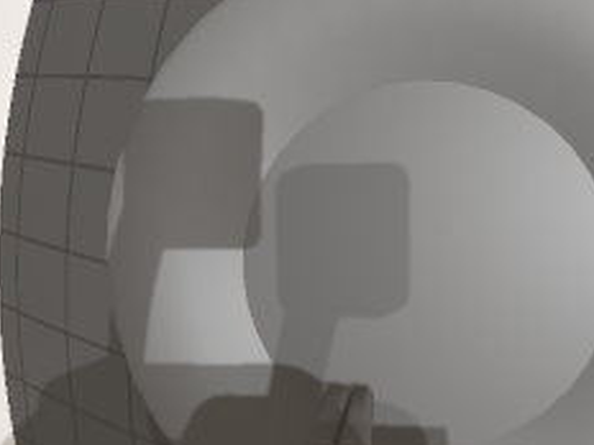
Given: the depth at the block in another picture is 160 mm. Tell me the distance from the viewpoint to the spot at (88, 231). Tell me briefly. Approximately 170 mm.
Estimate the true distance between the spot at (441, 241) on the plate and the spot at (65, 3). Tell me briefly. It comes to 169 mm.
